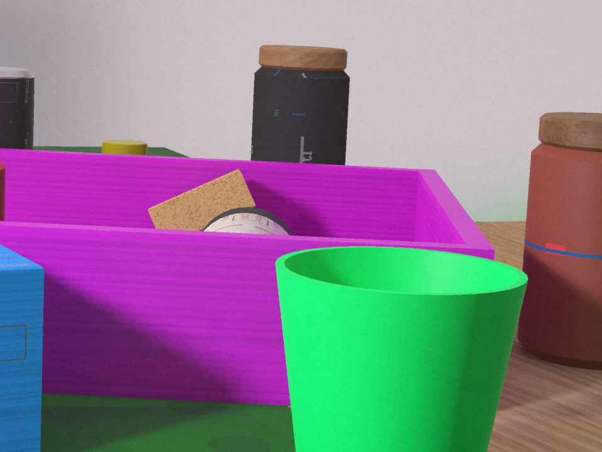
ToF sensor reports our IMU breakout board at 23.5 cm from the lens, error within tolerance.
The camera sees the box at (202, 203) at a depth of 82.1 cm.
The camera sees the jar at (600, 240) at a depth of 71.1 cm.
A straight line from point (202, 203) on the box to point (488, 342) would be 36.9 cm long.
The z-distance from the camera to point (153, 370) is 63.2 cm.
